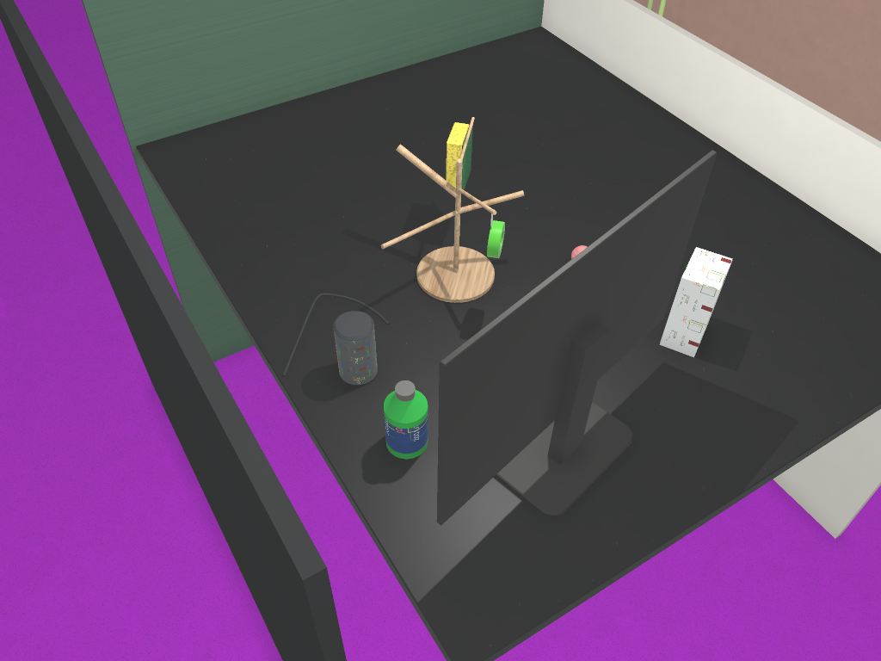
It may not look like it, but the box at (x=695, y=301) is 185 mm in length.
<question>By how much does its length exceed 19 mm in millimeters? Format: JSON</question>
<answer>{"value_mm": 166}</answer>
